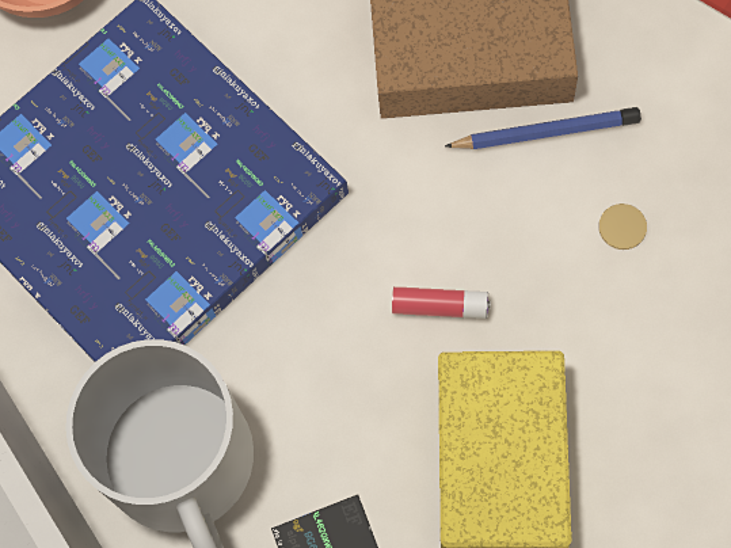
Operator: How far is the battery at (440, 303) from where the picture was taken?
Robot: 33 in.
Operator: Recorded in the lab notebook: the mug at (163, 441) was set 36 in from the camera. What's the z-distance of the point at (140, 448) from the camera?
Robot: Depth: 36 in.
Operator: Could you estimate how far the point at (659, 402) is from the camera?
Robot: The camera is 35.9 in from the point at (659, 402).
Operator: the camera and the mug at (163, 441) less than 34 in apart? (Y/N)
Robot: N
